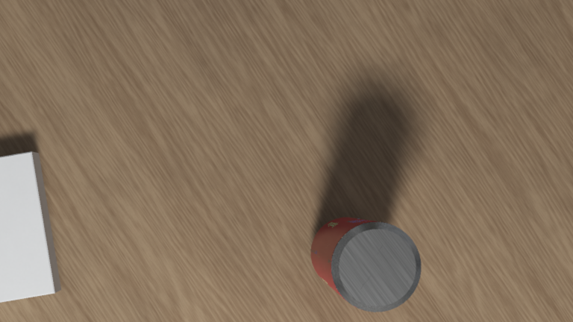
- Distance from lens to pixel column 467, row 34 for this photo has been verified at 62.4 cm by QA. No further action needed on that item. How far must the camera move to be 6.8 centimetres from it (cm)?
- 55.6 centimetres
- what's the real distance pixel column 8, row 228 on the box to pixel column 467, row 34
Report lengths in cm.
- 36.7 centimetres
